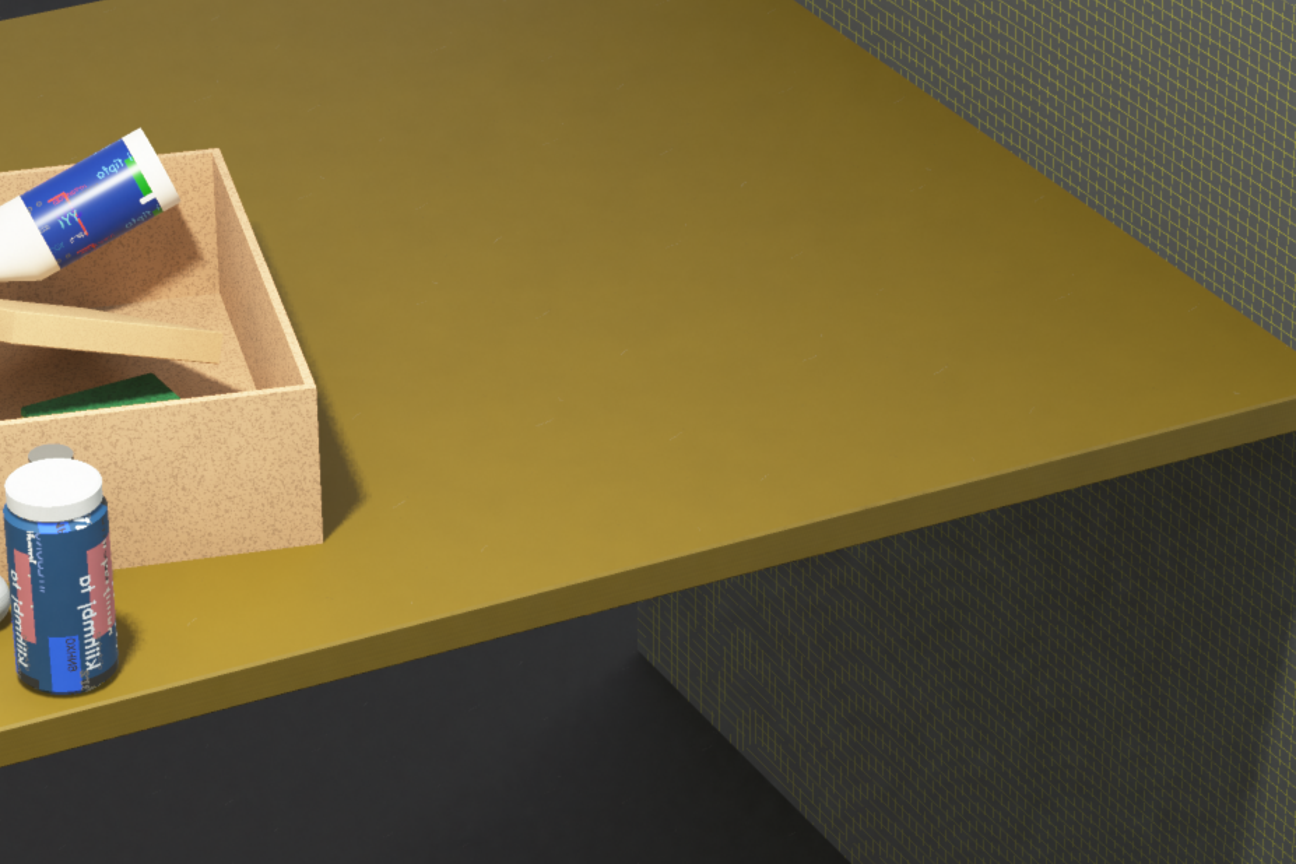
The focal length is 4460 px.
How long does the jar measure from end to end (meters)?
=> 0.15 m.
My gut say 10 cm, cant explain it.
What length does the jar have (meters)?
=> 0.15 m.
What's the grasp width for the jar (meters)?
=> 0.07 m.
